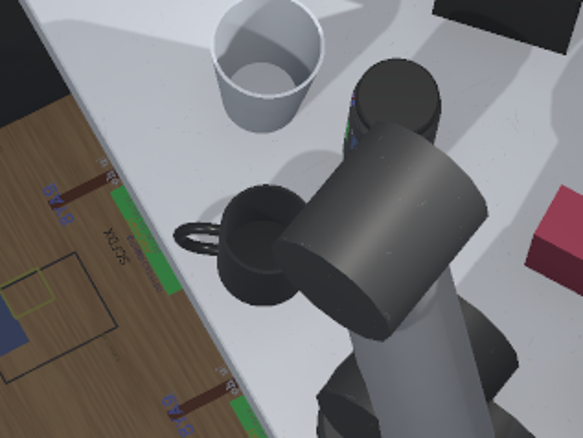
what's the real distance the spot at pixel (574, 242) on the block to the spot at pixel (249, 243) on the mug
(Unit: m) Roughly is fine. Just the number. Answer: 0.3
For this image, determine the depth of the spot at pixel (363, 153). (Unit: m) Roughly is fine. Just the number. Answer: 3.1
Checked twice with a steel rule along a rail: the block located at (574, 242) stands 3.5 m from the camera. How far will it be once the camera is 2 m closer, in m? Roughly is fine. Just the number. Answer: 1.5
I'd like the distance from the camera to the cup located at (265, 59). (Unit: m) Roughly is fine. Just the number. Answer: 3.6
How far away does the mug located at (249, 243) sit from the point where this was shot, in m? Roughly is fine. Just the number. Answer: 3.6
